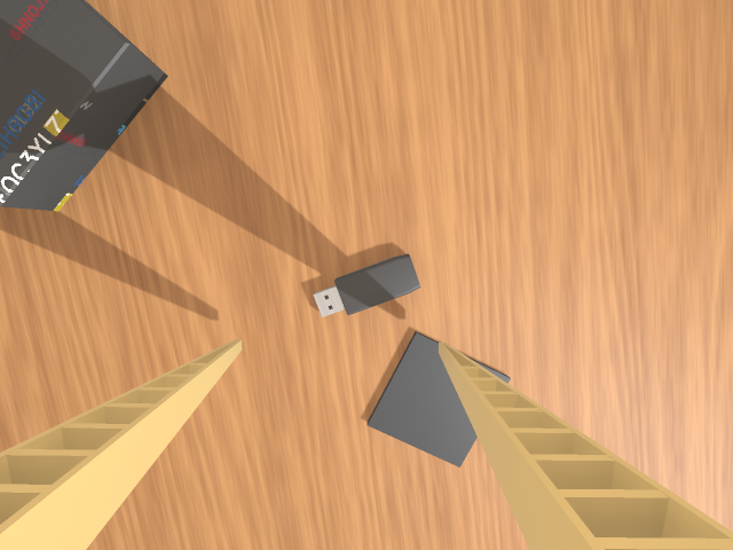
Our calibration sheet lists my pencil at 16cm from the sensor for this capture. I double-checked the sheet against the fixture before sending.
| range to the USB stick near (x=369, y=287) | 16cm |
